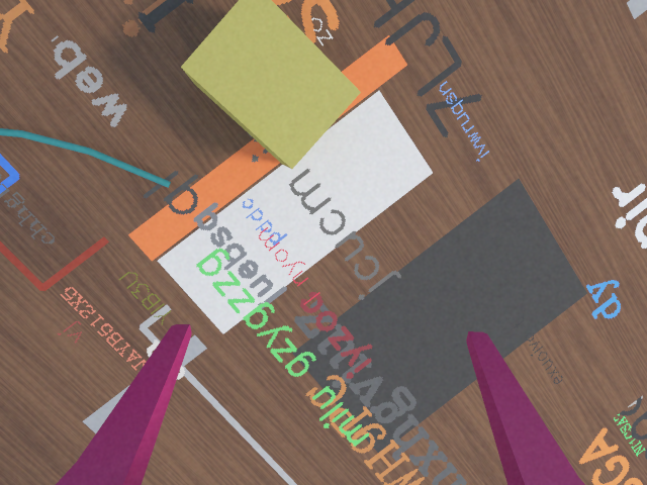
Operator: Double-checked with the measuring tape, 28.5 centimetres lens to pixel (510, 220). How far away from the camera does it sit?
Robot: 28.5 centimetres
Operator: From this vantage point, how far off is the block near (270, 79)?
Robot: About 19.2 centimetres
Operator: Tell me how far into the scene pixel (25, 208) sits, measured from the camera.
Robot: About 23.9 centimetres
